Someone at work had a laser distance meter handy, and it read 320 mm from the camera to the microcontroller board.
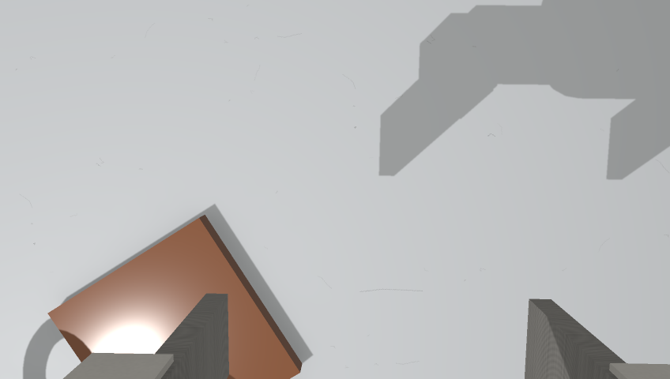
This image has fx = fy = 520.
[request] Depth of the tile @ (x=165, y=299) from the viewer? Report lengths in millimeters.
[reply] 226 mm
